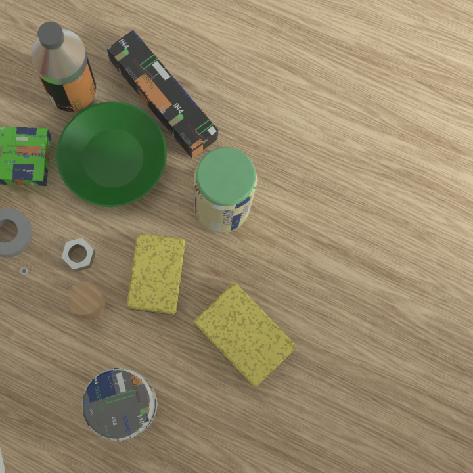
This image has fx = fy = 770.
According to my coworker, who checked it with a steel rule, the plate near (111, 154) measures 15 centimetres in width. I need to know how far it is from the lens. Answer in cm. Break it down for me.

Physical size ≈ 15.0 cm (your figure)
Edges: (56, 154), (166, 154)
Size in pixels = 166 - 56 = 110 px
Depth = focal length · physical size / size in pixels = 770 · 15.0 / 110 = 105.0 cm
